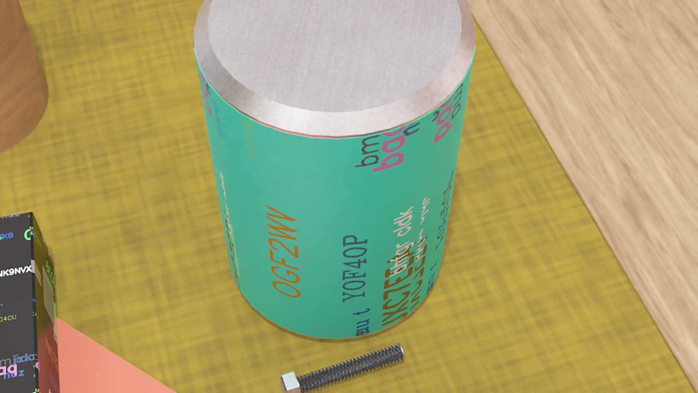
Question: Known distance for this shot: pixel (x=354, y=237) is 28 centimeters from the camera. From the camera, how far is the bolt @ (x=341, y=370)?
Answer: 31.8 centimeters

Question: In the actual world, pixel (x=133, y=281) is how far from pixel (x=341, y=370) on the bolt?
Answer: 8.3 centimeters

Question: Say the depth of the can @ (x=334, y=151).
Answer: 24.8 centimeters

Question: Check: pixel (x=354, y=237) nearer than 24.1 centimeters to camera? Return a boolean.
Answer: false

